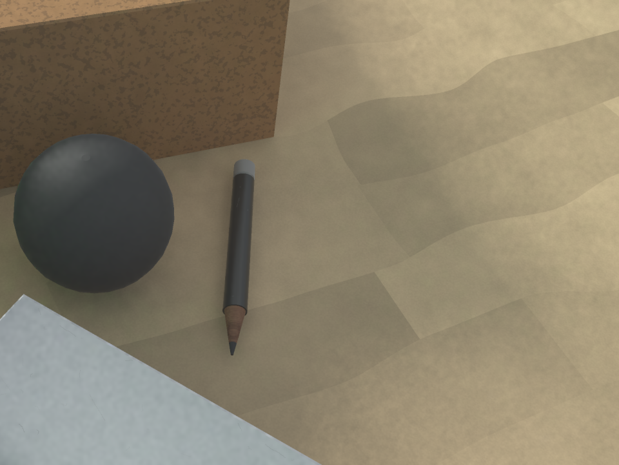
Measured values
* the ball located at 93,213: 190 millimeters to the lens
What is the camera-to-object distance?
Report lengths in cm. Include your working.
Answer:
Distance from the camera ≈ 19.0 cm (as stated)
So the depth is 19.0 cm.
